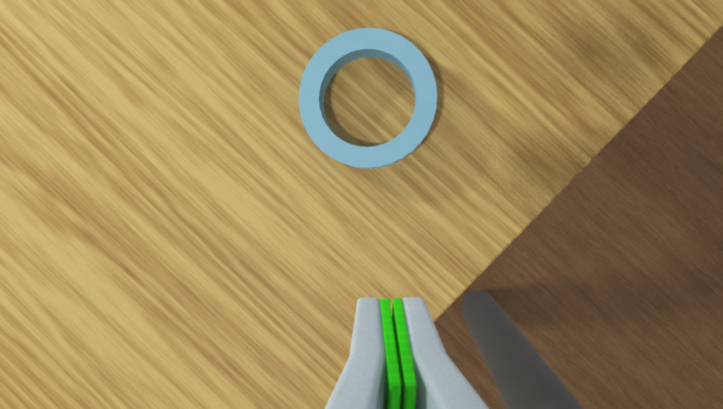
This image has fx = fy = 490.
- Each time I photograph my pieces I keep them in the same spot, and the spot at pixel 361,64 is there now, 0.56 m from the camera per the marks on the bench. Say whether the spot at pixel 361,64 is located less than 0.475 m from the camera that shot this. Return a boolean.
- false
